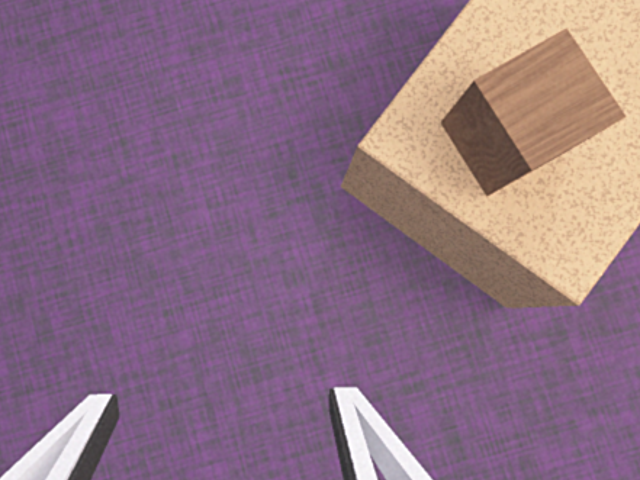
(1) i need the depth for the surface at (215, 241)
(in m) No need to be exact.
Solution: 0.23 meters
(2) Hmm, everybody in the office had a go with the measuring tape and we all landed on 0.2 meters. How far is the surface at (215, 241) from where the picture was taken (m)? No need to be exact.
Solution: 0.2 meters
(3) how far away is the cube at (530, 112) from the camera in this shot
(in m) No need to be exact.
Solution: 0.13 meters
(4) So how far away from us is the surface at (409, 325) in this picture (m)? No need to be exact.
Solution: 0.2 meters
